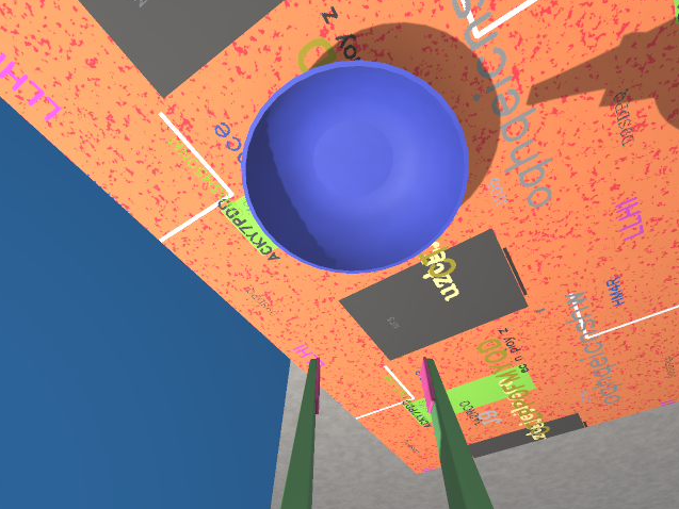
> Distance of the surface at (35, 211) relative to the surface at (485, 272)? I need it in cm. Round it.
67 centimeters
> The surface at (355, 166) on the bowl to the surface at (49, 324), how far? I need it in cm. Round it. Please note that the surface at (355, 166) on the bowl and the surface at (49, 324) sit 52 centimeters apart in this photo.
52 centimeters
